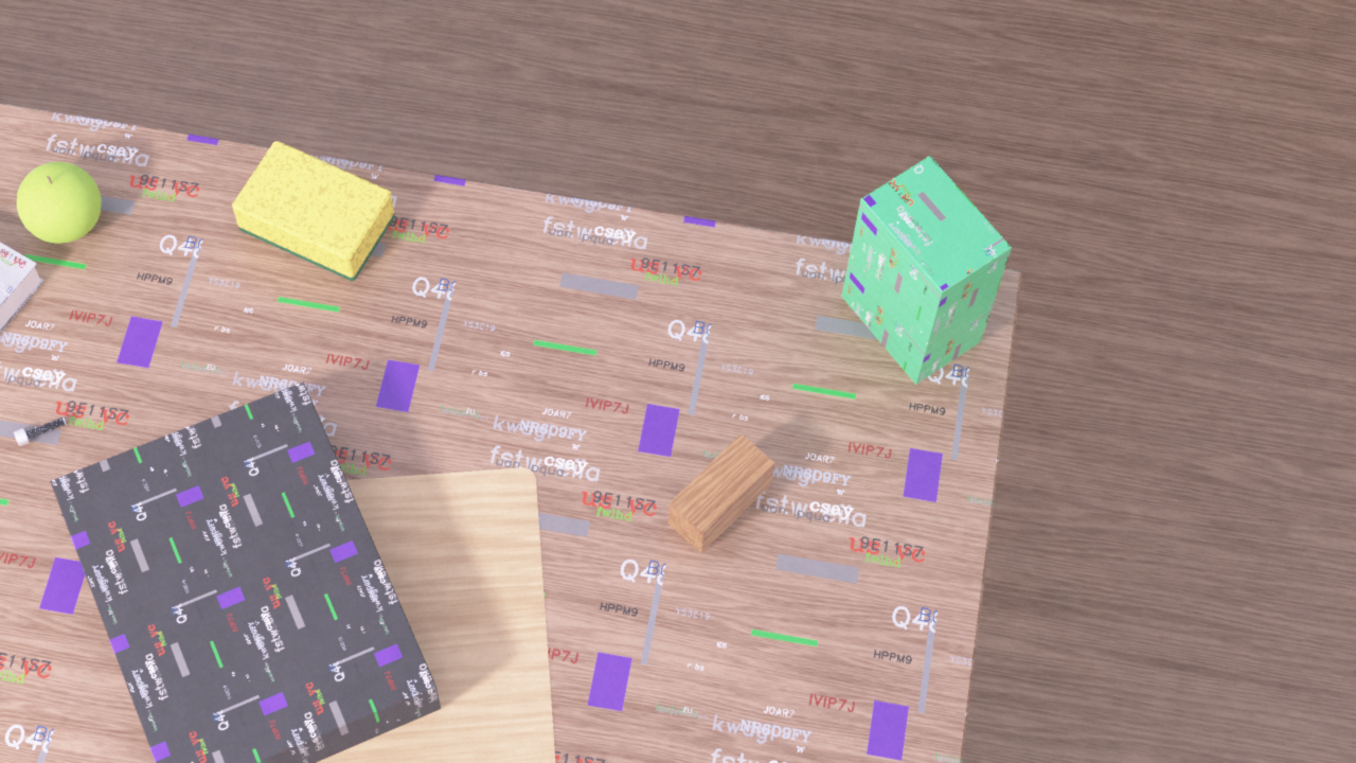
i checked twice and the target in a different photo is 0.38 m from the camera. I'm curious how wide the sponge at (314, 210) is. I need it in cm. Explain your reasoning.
Distance from the camera ≈ 180.3 cm
Edges: (293, 255), (333, 167)
Size in the image = √((333 - 293)² + (255 - 167)²) = 97 px
Focal length ≈ 2280 px
Real size = distance from the camera · size in the image / focal length = 180.3 · 97 / 2280 = 7.7 cm
